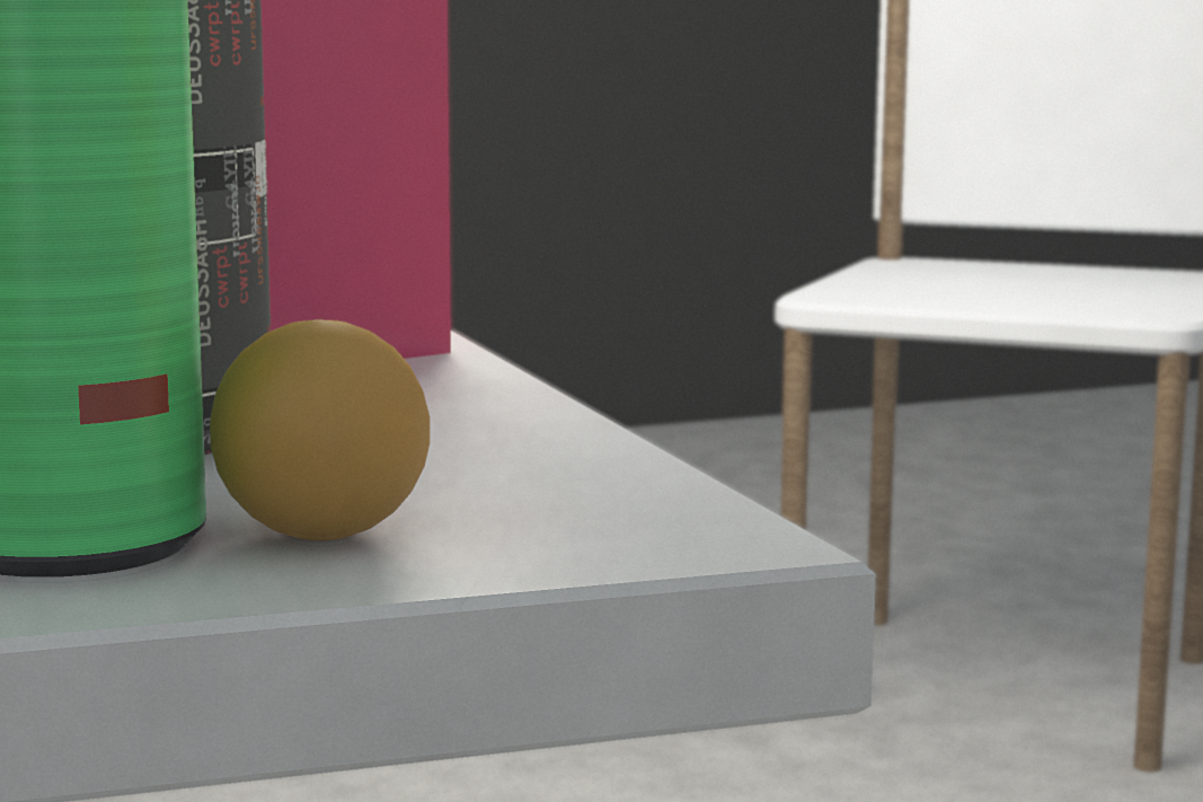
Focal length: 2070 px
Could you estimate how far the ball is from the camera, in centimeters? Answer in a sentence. The depth at the ball is 38.1 cm.
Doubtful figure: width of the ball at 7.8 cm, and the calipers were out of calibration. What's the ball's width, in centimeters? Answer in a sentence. In reality, the ball is 4.2 cm wide.
